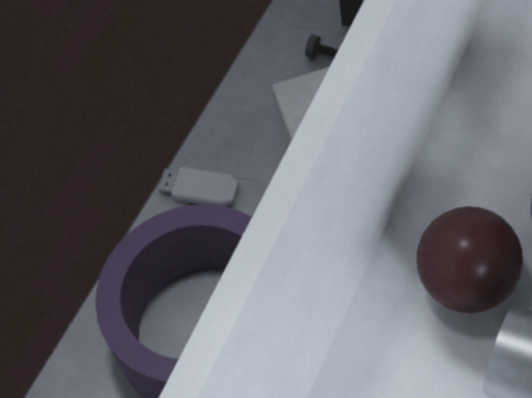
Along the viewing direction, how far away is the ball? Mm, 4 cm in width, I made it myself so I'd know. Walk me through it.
Actual span = 4.0 cm (from the question)
Endpoints: (431, 222), (506, 297)
Apparent span = √((506 − 431)² + (297 − 222)²) = 106 px
Focal length ≈ 1290 px
Distance from the camera = focal length × actual span ÷ apparent span = 1290 × 4.0 ÷ 106 = 48.7 cm
